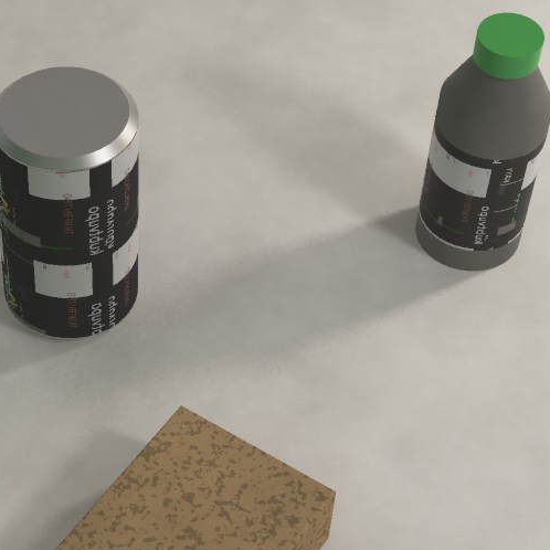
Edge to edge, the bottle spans 5.2 centimetres.
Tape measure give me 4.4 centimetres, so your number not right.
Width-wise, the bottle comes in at 4.4 centimetres.
